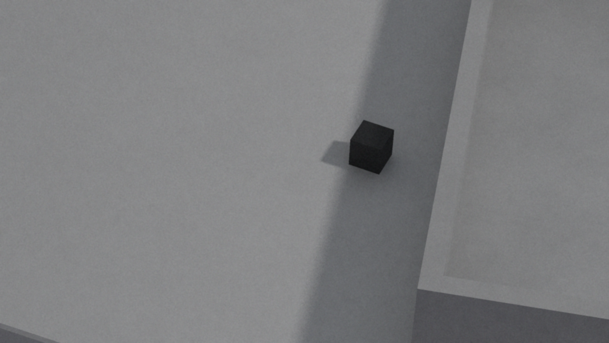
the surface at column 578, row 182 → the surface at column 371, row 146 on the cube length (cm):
13.4
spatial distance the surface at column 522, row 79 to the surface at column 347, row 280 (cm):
22.2
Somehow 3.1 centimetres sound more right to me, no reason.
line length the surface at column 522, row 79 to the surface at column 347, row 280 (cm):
22.2
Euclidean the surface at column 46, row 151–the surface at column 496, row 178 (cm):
28.7
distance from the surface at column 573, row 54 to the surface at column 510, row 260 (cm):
20.7
